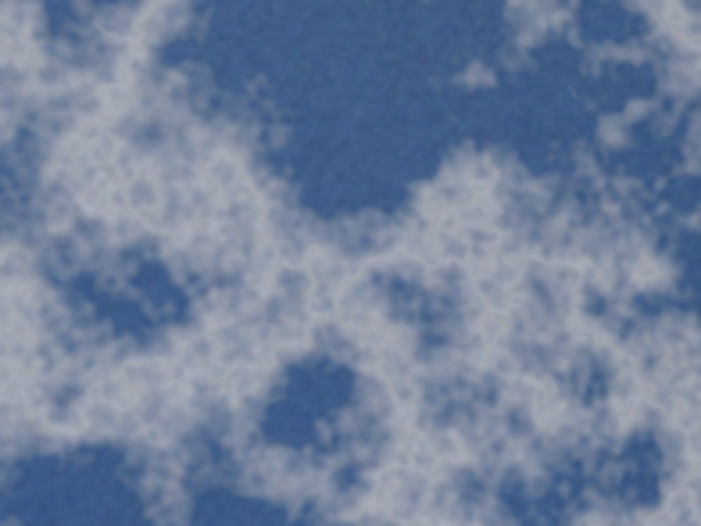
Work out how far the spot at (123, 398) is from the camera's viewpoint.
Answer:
About 22.5 cm.
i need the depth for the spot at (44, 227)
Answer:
The spot at (44, 227) sits about 22.4 cm away.
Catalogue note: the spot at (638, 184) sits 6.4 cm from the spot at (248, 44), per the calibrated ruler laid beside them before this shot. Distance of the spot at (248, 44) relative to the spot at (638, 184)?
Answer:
I'll go with the given 6.4 cm.
